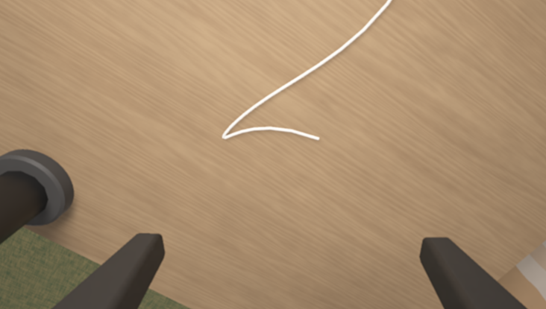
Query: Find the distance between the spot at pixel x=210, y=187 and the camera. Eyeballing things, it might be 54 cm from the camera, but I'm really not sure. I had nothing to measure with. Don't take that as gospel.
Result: ~38.6 cm
